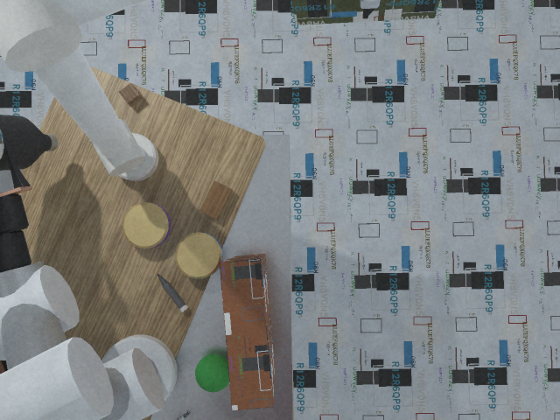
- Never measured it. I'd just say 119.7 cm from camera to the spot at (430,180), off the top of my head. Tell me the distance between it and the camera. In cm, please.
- 174.9 cm
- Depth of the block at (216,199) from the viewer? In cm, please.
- 106.6 cm
